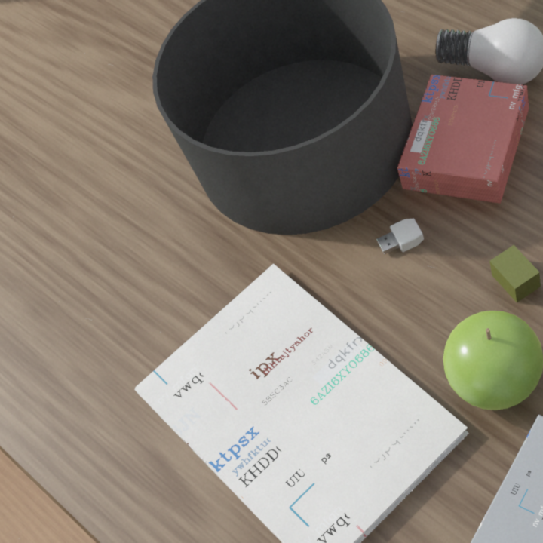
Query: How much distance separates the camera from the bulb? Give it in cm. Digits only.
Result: 78
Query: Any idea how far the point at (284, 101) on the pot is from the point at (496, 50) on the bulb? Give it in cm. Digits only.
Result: 16.9
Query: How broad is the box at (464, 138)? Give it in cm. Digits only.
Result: 7.6
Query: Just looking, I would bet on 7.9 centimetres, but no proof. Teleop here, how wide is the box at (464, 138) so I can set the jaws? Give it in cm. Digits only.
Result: 7.6
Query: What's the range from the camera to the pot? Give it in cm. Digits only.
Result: 84.3
